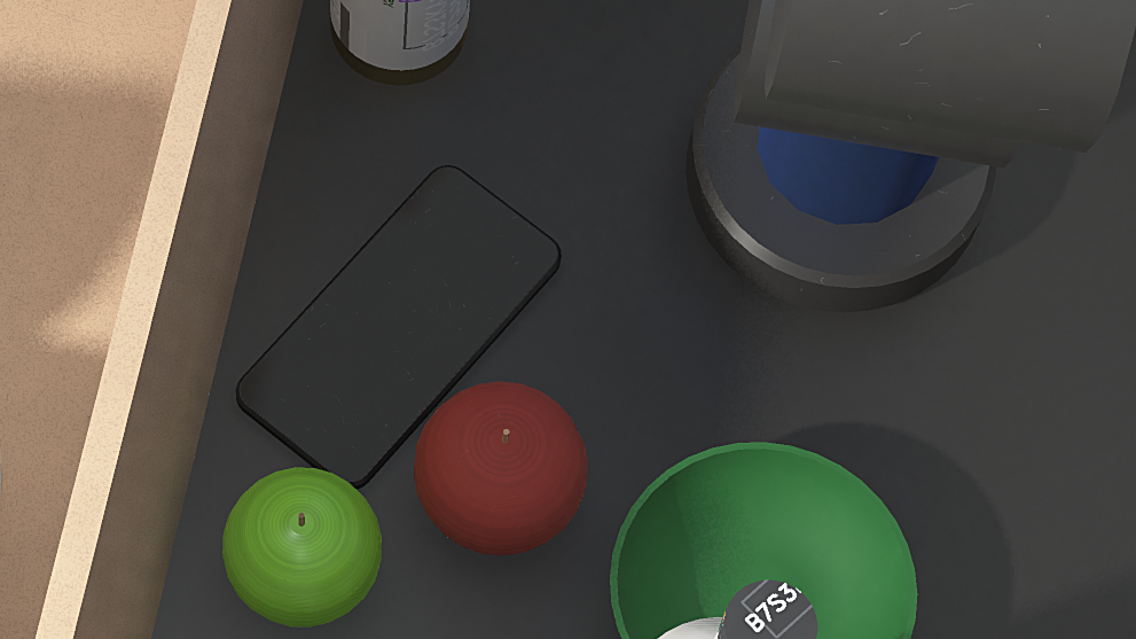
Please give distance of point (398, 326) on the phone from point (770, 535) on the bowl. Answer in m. around 0.18 metres
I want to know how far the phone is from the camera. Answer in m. around 1.31 metres
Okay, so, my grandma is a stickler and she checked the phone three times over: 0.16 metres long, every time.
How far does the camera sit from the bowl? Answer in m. around 1.39 metres
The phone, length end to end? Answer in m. 0.16 metres
